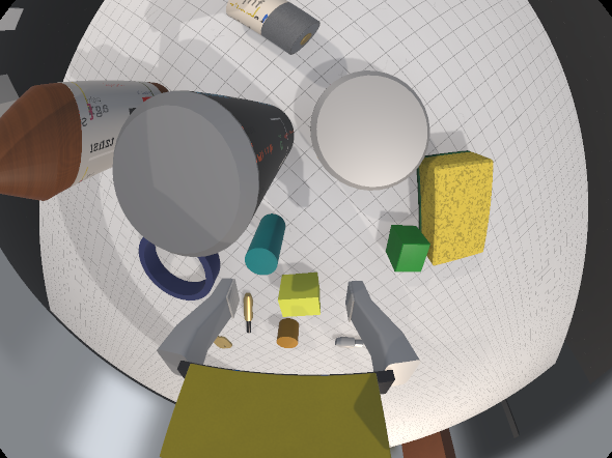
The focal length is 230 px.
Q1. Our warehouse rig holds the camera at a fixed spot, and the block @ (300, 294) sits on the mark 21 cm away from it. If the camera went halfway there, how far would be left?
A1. 10.5 cm

